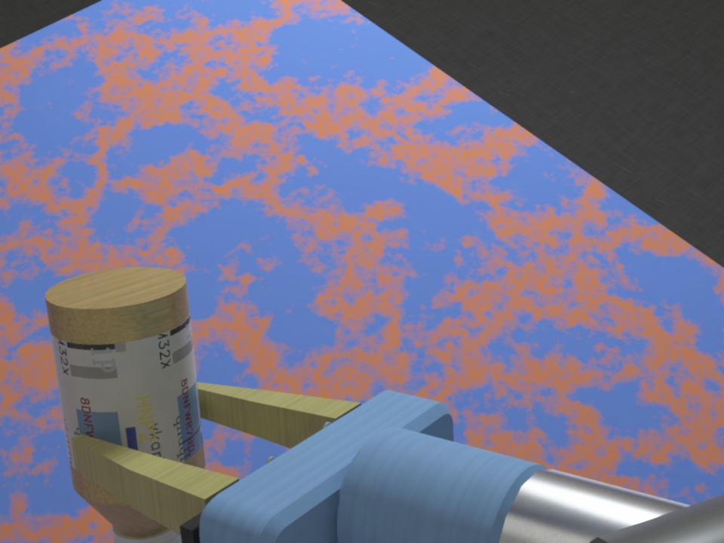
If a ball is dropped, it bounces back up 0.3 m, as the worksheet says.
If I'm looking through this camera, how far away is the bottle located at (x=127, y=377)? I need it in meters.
Around 0.408 m

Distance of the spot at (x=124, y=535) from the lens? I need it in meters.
Around 0.449 m

